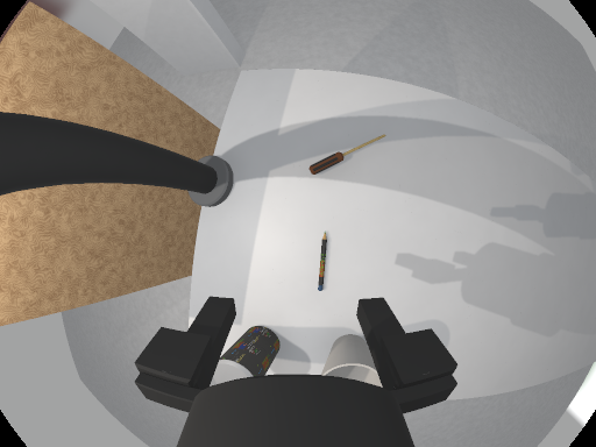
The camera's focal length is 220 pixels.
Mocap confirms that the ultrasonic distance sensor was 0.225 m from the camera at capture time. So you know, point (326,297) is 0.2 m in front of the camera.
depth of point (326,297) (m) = 0.2
